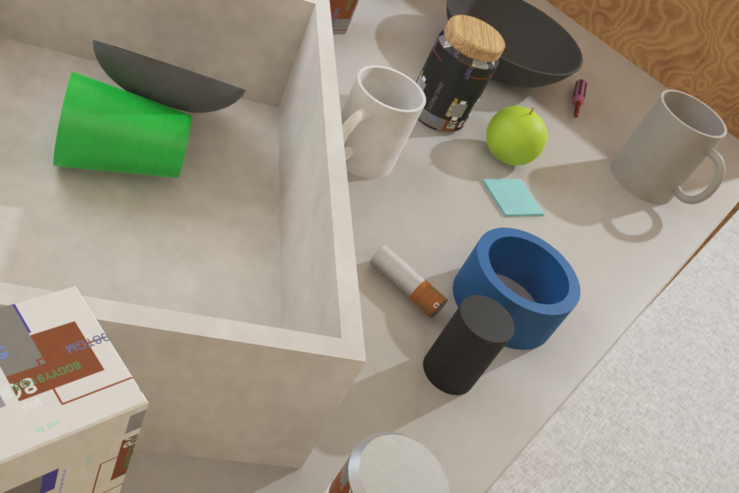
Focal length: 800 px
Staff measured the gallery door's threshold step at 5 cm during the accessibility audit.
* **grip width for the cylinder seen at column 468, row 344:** 4 cm
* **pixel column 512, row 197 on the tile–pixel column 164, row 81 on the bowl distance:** 38 cm
